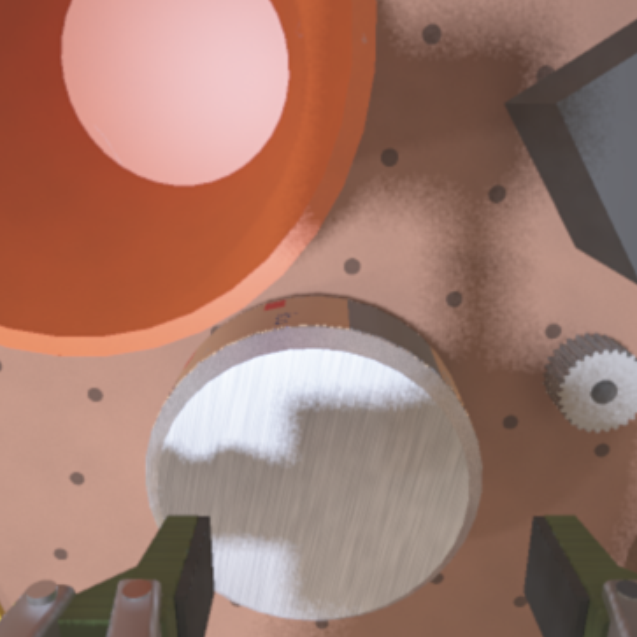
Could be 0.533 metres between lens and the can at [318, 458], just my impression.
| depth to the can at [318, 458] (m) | 0.162 |
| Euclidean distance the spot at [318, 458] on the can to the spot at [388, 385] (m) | 0.025 |
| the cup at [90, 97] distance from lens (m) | 0.169 |
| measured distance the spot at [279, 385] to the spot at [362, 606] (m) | 0.067 |
